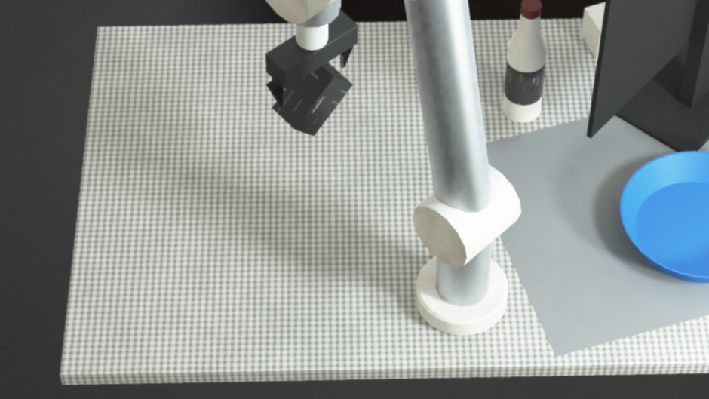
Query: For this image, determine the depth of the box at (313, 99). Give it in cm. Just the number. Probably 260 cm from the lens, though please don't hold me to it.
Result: 248
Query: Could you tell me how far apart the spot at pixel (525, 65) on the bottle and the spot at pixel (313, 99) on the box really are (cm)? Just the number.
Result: 37
